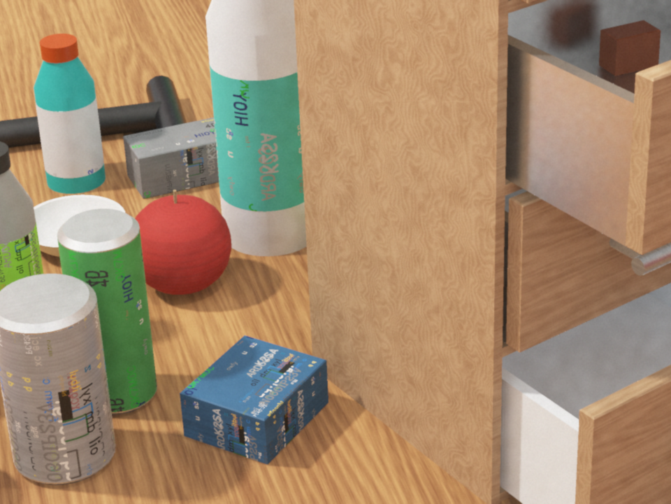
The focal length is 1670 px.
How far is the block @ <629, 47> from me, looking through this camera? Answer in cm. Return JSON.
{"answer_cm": 102.2}
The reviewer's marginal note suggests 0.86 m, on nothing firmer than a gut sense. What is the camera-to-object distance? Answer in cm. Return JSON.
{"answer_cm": 102.2}
